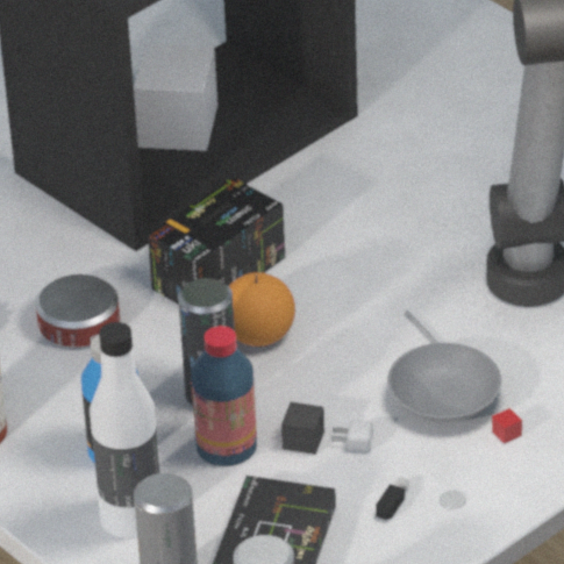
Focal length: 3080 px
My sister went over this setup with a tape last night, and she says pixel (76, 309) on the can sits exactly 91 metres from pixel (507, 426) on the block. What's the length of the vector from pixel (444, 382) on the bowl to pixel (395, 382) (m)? 0.05 metres.
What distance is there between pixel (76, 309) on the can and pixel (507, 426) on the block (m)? About 0.46 metres, going by the photo. Is 91 metres a typo?
